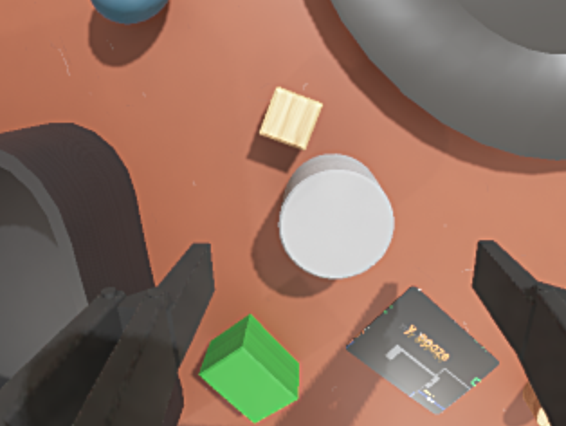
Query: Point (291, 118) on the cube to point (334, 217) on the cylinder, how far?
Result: Straight-line distance, point (291, 118) on the cube to point (334, 217) on the cylinder: 1.8 inches.
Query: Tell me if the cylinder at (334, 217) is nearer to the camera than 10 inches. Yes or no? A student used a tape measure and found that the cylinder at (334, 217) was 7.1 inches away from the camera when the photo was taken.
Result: yes
